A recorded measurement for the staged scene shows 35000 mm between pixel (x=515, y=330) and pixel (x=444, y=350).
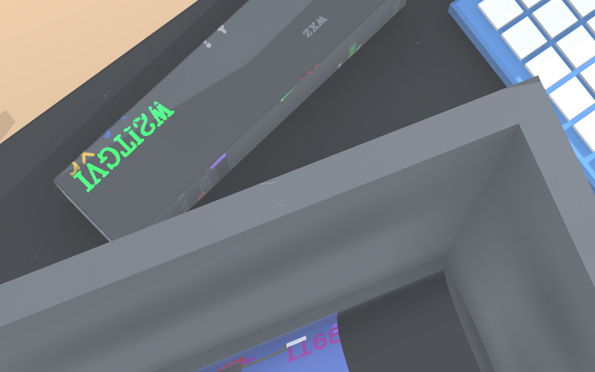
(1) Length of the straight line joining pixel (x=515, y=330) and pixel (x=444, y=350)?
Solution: 35000 mm can't be right. It looks like about 114 mm.
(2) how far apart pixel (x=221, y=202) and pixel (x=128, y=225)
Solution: around 195 mm
